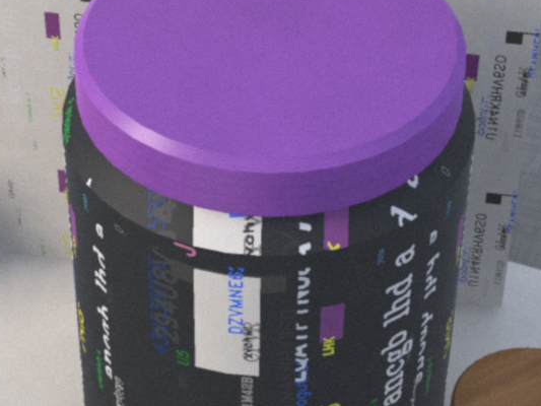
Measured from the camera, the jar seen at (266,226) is 356 mm away.
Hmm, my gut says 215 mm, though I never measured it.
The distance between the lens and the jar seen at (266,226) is 356 mm.
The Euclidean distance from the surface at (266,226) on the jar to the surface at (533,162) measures 210 mm.
